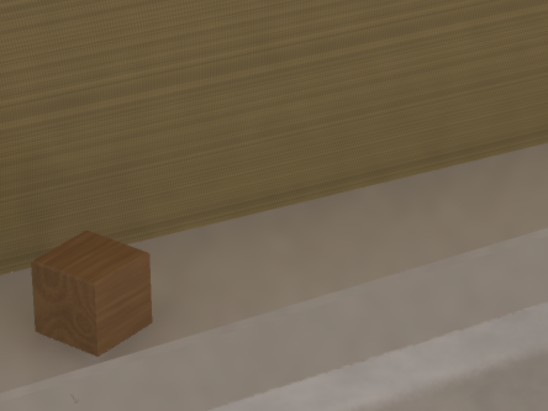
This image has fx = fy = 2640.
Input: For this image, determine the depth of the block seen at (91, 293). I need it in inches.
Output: 32.5
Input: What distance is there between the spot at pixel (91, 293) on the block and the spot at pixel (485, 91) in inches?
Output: 7.6
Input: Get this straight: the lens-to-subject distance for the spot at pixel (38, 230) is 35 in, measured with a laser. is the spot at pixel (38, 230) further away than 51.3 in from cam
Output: no
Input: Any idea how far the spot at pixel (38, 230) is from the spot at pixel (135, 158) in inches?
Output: 1.6
